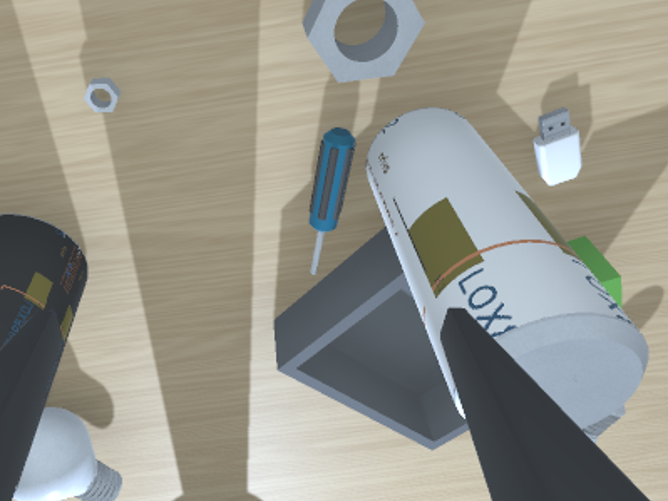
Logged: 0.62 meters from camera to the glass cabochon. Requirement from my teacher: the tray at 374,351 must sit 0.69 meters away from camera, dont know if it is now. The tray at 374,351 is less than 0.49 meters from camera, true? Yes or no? Yes
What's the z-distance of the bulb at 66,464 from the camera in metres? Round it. About 0.31 meters
